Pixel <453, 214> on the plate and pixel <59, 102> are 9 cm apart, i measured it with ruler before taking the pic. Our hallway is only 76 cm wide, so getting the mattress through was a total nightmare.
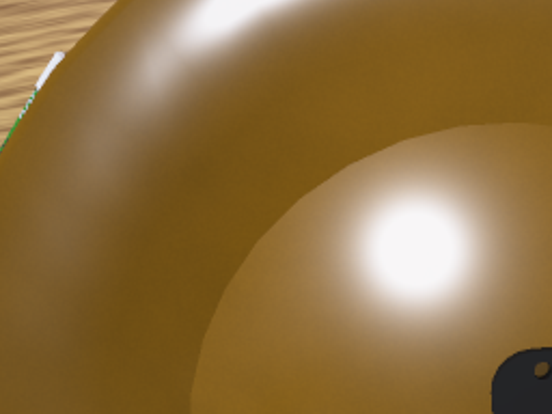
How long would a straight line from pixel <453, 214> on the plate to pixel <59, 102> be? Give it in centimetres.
9 cm
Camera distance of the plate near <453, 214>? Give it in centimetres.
15 cm
